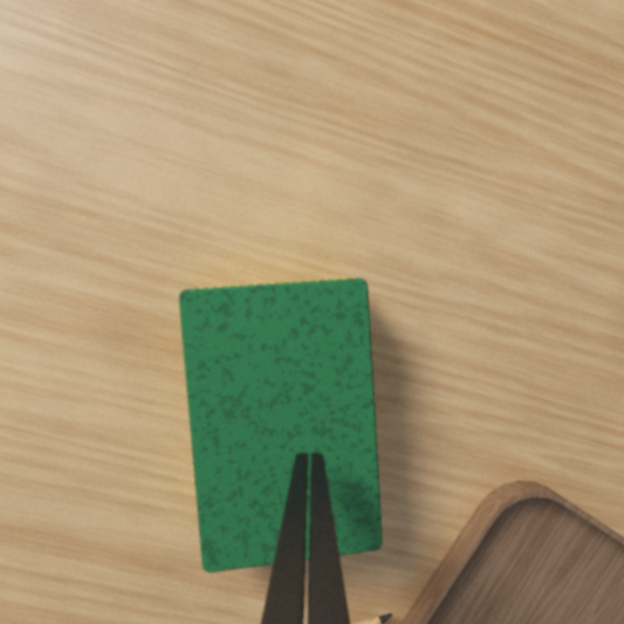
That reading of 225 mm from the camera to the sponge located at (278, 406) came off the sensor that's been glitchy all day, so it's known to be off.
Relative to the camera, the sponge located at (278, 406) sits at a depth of 177 mm.
